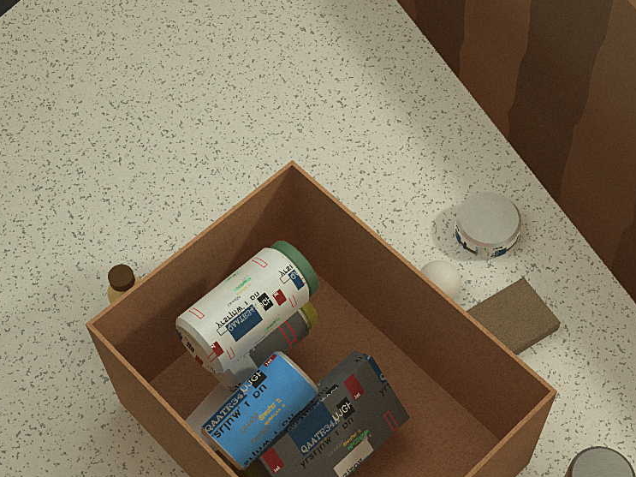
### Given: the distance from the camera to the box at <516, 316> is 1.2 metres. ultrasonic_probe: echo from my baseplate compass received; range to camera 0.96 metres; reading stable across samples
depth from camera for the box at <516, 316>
1.2 metres.

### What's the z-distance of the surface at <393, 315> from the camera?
Roughly 1.16 metres.

